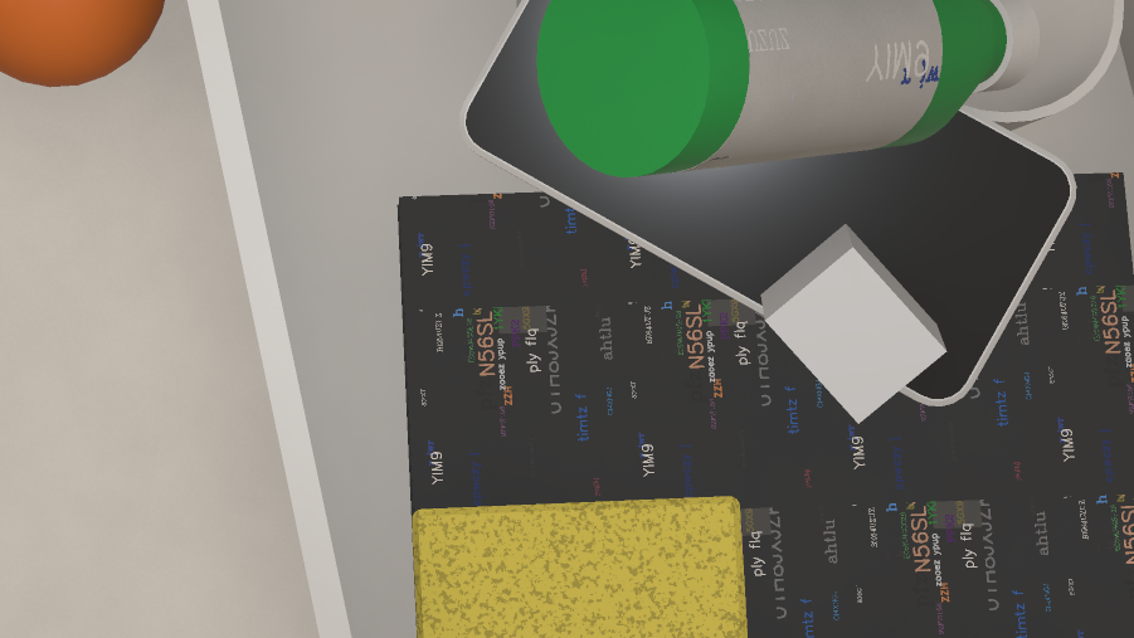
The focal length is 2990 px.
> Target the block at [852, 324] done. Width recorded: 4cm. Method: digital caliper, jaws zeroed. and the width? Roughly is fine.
That's given as 4cm.
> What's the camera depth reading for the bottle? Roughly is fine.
The camera is 68cm from the bottle.
